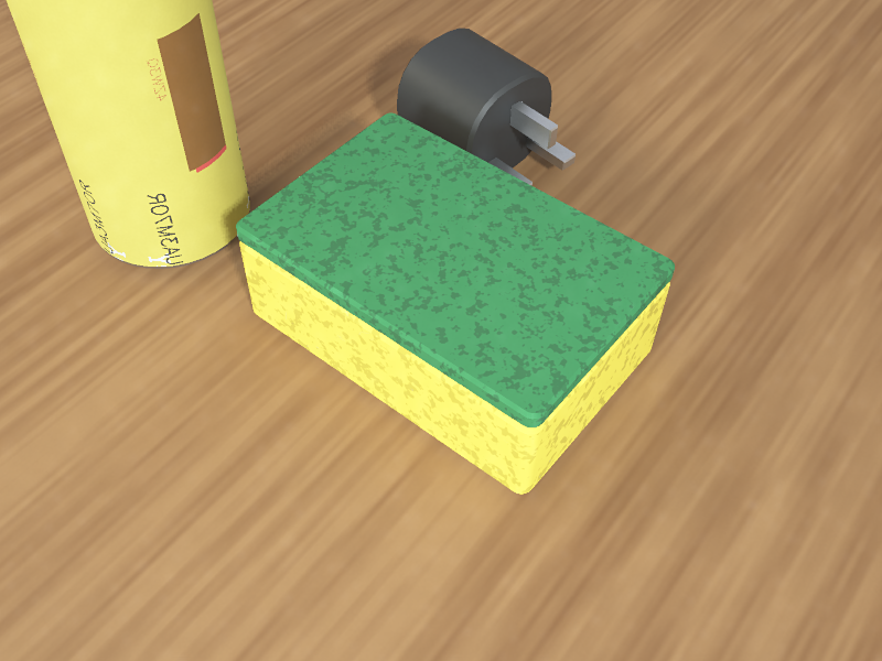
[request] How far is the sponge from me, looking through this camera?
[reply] Around 25.7cm
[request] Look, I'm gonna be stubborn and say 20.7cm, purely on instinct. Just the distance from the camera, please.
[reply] Around 25.7cm
